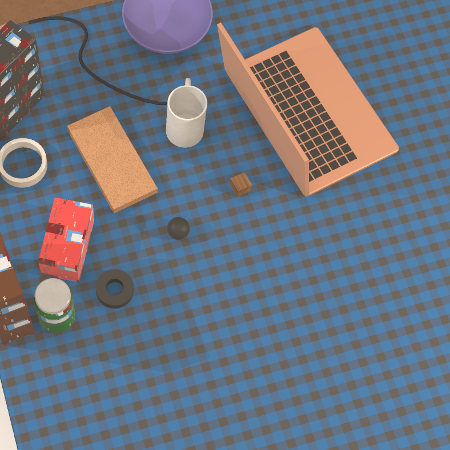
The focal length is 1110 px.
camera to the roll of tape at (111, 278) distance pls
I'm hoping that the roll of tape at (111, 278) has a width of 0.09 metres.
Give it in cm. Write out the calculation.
True size: about 6.6 cm
Edge pixels: (96, 288), (133, 288)
Size in the image = 133 - 96 = 37 px
Distance = focal length * true size / size in the image = 1110 * 6.6 / 37 = 198.0 cm
